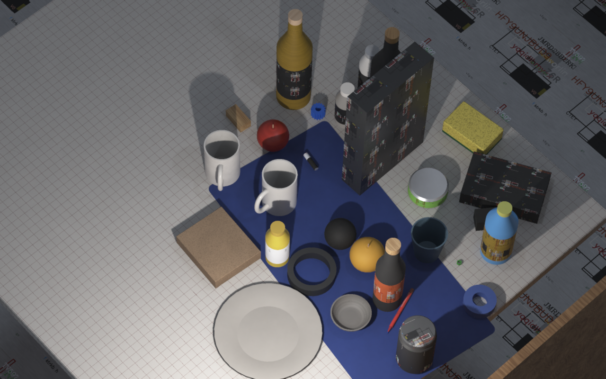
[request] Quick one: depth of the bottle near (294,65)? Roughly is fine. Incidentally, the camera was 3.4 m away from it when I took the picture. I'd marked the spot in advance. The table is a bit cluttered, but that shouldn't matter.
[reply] 3.4 m
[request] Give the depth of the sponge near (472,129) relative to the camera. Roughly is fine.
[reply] 3.5 m
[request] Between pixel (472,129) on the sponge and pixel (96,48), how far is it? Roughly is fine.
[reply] 0.7 m
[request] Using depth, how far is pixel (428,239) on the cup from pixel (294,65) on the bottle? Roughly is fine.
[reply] 0.4 m
